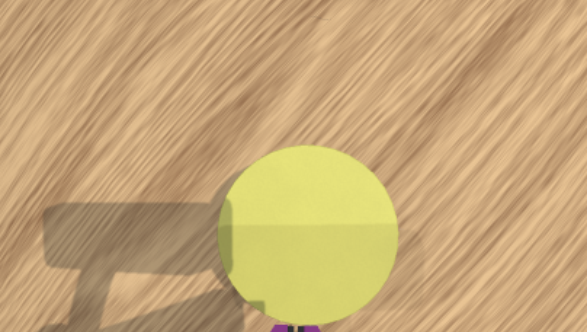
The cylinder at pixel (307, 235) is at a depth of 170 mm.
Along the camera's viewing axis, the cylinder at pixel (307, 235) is 170 mm out.
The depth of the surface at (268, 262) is 171 mm.
